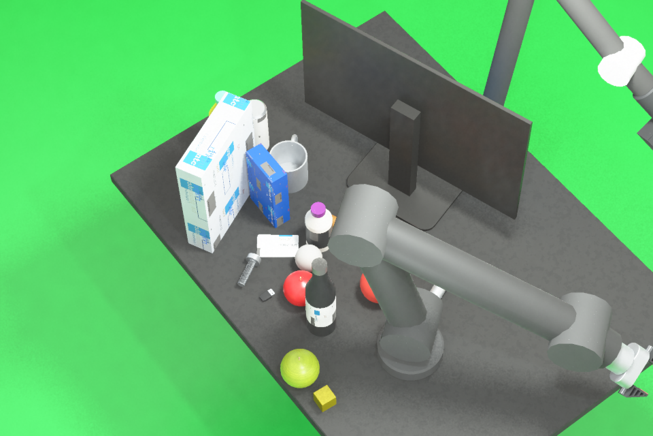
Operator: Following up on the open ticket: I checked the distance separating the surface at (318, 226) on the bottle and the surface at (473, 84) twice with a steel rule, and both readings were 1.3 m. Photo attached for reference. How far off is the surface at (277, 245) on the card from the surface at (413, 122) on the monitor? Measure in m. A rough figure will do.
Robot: 0.4
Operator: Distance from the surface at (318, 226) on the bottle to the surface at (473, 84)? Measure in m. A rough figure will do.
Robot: 1.3
